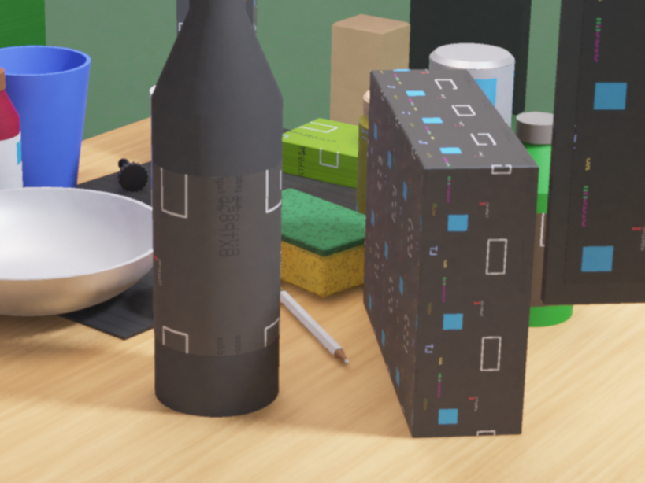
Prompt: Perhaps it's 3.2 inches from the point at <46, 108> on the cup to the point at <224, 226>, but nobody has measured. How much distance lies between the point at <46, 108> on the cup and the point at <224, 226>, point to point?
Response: 15.7 inches

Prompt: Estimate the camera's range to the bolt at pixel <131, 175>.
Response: 56 inches

